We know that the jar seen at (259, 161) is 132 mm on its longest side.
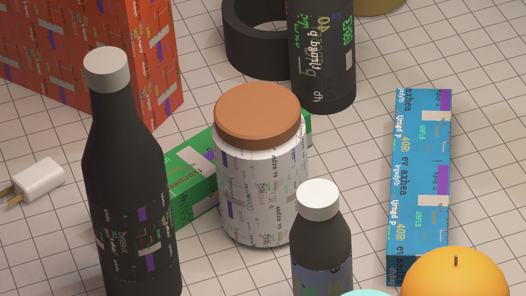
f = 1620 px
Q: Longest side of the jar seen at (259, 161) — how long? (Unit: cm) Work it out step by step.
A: True size = 13.2 cm (from the question)
Answer: 13.2 cm
